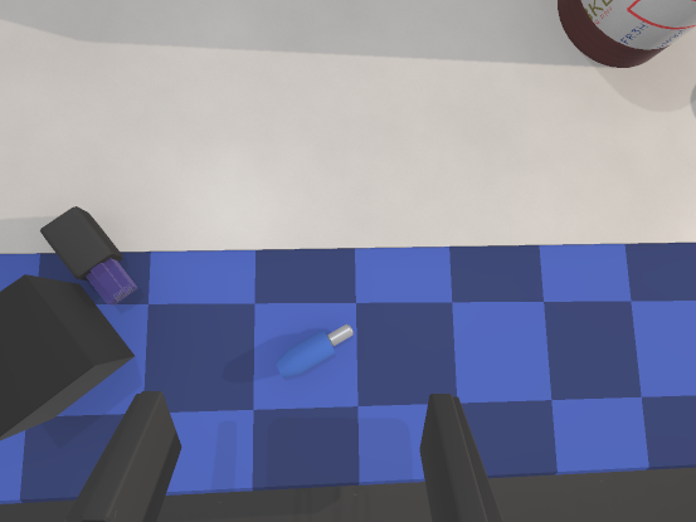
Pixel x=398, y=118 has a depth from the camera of 20 cm.
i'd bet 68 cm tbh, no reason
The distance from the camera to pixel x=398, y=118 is 20 cm.
